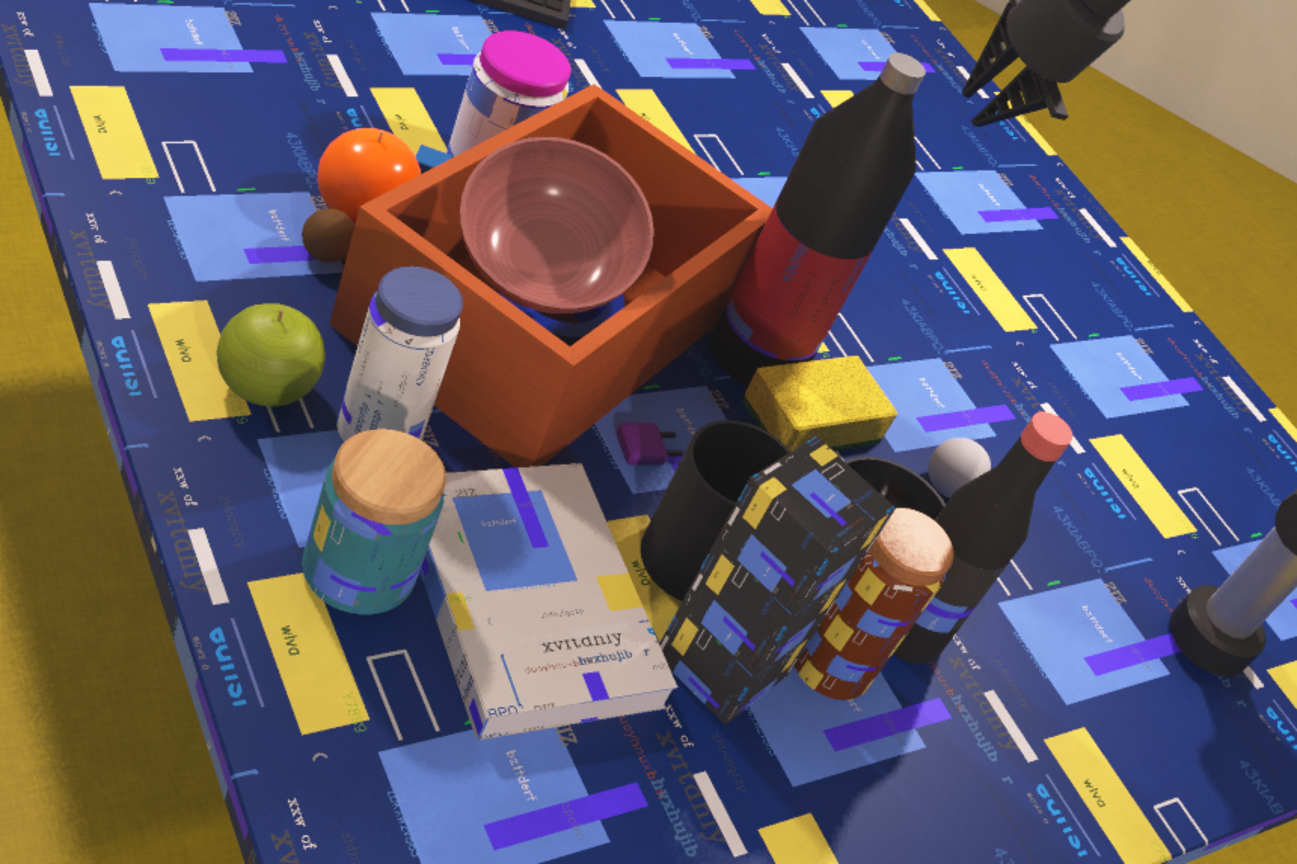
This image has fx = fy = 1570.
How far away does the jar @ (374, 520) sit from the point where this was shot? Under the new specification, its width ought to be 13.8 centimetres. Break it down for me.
Real span ≈ 7.3 cm
Opposite edges: (319, 503), (431, 540)
Apparent span = √((431 − 319)² + (540 − 503)²) = 118 px
Depth = focal length × real span ÷ apparent span = 1570 × 7.3 ÷ 118 = 97.1 cm
